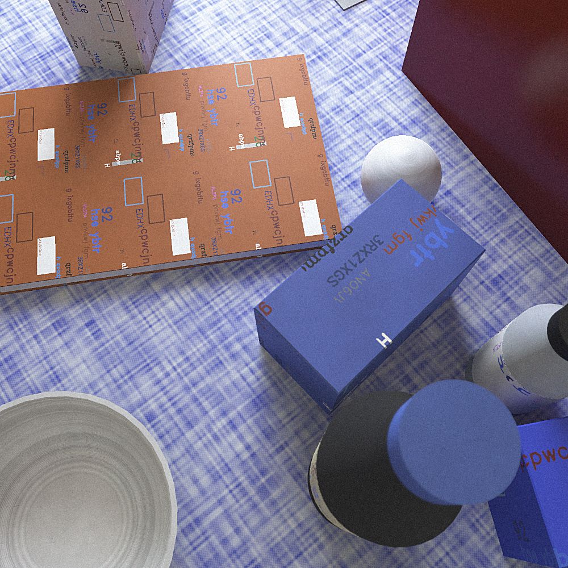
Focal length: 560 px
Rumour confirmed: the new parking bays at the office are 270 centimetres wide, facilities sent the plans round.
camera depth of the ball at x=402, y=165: 37.4 centimetres
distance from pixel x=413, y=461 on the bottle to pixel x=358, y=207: 30.6 centimetres
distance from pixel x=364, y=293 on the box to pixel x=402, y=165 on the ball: 10.7 centimetres
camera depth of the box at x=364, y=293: 31.8 centimetres
